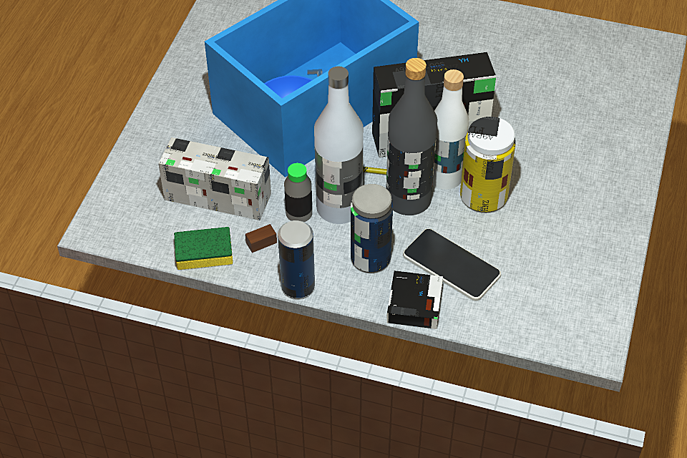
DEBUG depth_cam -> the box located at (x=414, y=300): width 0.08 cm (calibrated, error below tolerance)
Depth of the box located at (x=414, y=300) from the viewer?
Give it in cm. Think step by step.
0.08 cm can't be right, so I'll go by the picture.
Real size ≈ 7.5 cm
Opposite edges: (390, 296), (439, 302)
Size in the image = √((439 - 390)² + (302 - 296)²) = 49 px
Focal length ≈ 1280 px
Distance = focal length × real size / size in the image = 1280 × 7.5 / 49 = 195.9 cm
